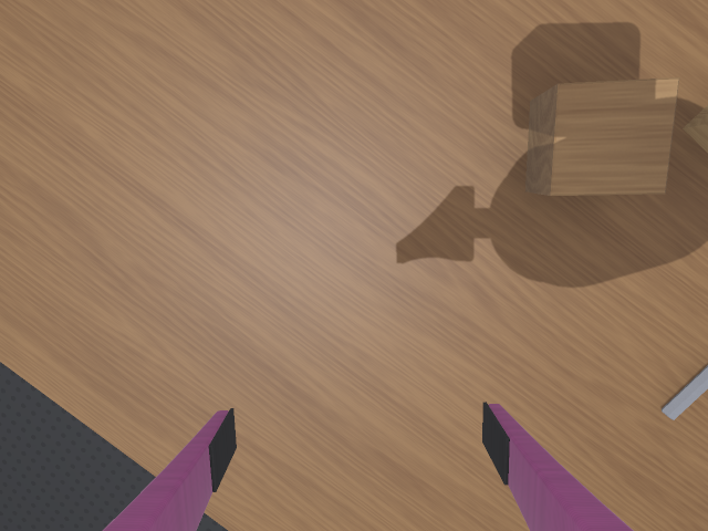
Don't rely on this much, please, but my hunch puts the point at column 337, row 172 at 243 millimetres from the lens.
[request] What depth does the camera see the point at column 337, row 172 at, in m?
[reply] 0.252m
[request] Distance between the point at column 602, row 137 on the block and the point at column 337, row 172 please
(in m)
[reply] 0.134m
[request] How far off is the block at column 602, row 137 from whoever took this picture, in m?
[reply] 0.186m
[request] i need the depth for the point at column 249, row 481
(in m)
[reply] 0.306m
